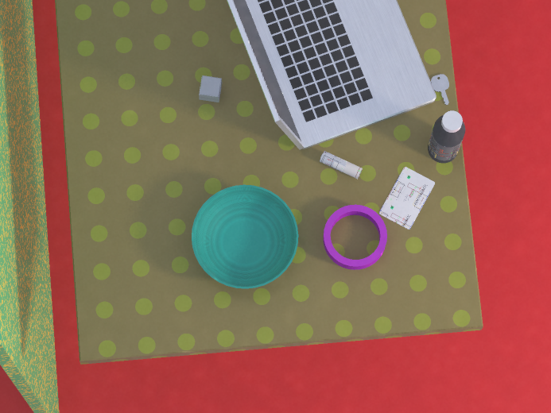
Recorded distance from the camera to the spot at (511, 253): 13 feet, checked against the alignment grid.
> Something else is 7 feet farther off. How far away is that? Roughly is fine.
20 feet
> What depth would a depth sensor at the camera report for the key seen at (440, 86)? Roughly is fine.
11 feet
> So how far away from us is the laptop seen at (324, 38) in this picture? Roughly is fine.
11 feet
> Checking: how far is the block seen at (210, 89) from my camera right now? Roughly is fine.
11 feet
